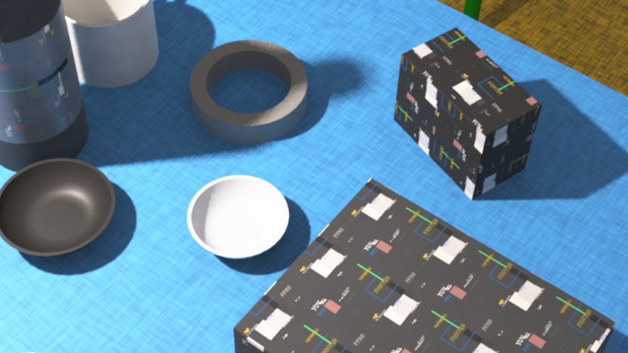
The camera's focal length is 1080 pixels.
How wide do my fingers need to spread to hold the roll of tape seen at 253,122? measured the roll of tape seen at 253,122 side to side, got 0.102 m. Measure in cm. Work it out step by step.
Physical size = 10.2 cm (from the question)
There's nothing to calculate: the width is 10.2 cm.
